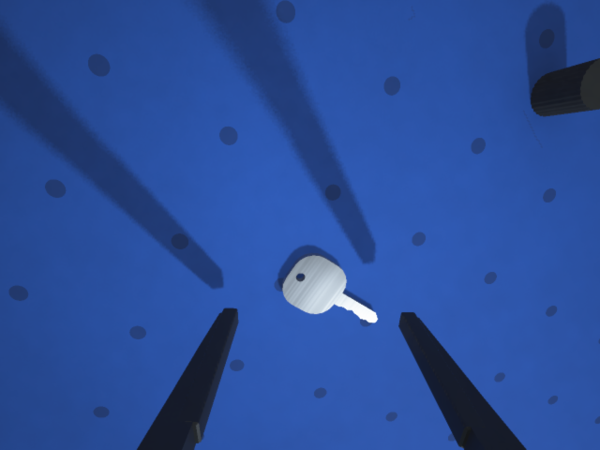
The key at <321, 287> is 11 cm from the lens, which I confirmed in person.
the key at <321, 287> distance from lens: 11 cm
